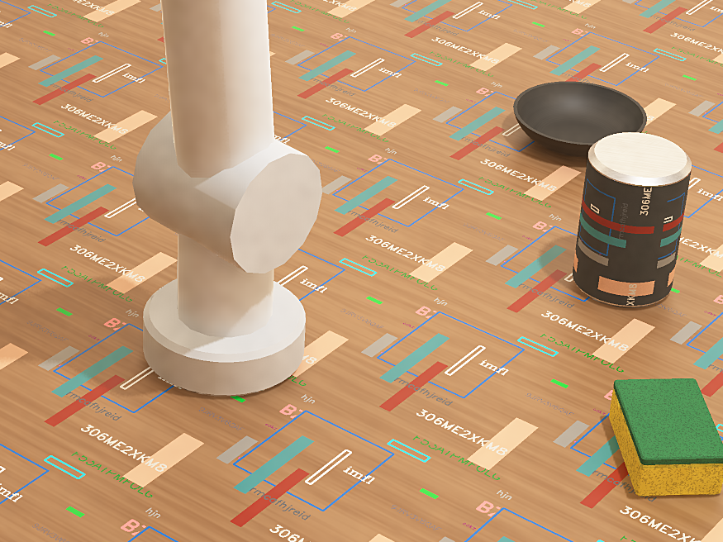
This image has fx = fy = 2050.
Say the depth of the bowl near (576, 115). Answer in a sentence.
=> The bowl near (576, 115) has a depth from the camera of 1.7 meters.
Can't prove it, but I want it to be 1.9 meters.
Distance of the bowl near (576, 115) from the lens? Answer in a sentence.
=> Measured from the camera, the bowl near (576, 115) is 1.7 meters away.
